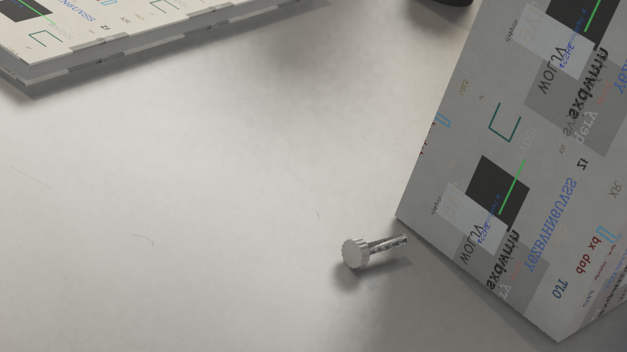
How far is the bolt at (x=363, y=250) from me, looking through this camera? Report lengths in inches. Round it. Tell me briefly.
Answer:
Maybe 14 in.
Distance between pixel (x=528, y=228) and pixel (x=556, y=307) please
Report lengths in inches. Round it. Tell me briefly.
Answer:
1 in or so.
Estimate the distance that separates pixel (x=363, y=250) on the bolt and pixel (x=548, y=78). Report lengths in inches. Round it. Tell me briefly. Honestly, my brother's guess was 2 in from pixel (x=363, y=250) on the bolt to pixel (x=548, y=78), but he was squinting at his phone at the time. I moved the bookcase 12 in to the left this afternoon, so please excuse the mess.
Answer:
It's about 3 in.
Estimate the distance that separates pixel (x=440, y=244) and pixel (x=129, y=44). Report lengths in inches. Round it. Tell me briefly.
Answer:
I get 6 in.
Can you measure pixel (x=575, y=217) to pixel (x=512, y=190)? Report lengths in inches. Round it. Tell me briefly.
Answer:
About 1 in apart.
